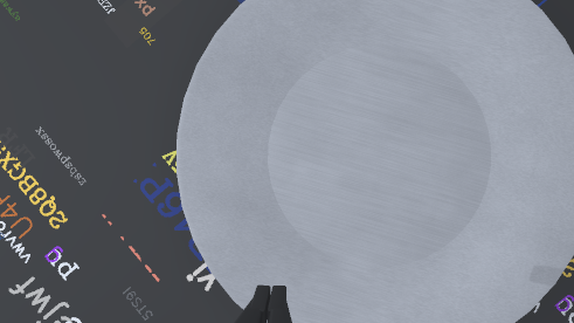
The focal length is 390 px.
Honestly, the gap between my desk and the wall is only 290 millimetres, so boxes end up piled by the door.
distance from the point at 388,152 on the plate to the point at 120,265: 184 millimetres
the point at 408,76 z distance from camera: 233 millimetres
